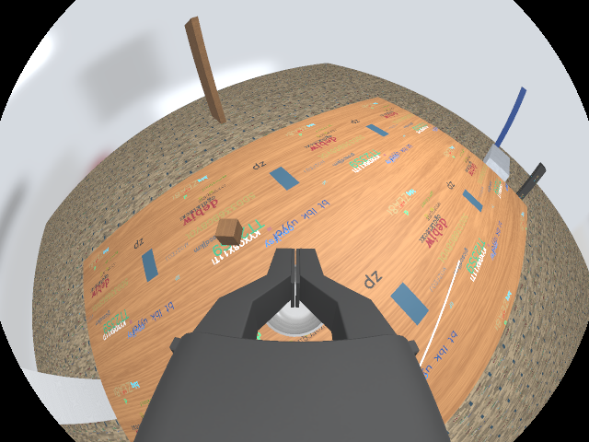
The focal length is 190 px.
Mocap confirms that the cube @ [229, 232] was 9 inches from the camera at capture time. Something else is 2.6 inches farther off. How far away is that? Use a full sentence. It works out to 11.6 inches.
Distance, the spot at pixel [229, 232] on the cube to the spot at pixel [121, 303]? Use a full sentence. From the spot at pixel [229, 232] on the cube to the spot at pixel [121, 303] it is 9.1 inches.
